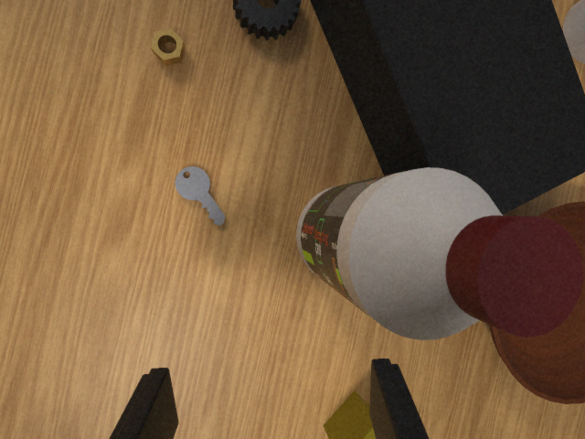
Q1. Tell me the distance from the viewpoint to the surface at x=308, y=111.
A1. 22.5cm

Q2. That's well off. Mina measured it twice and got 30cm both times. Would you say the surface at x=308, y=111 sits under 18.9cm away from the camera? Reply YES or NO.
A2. NO

